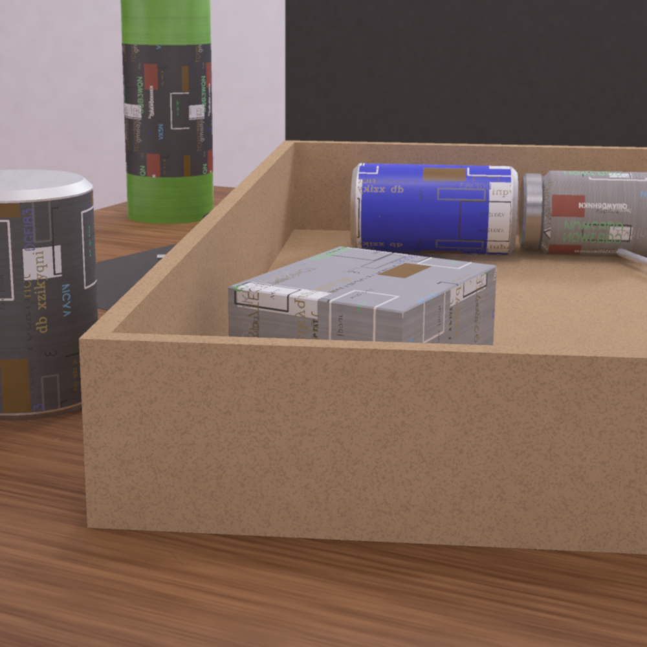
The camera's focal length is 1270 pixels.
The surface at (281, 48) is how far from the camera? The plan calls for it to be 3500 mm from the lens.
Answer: 3935 mm
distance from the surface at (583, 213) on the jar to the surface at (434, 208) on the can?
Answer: 109 mm
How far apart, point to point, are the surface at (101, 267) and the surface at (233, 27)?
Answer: 3113 mm
